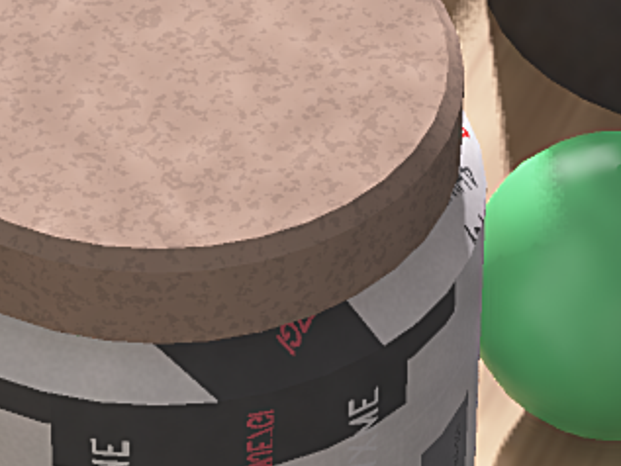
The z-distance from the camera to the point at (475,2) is 89.1 cm.
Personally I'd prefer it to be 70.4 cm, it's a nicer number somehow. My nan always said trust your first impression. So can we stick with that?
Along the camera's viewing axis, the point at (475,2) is 89.1 cm out.
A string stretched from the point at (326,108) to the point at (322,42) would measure 1.2 cm.
